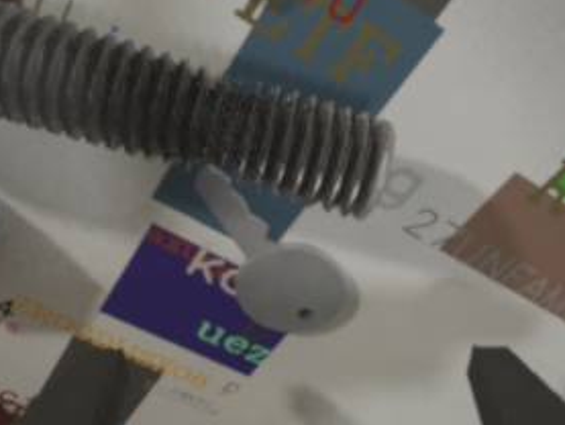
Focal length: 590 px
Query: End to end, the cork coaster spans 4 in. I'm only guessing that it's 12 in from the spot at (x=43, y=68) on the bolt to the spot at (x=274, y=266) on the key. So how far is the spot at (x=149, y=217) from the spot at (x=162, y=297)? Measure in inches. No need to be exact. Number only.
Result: 1
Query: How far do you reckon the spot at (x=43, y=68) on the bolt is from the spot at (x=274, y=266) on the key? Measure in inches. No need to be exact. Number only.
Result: 3
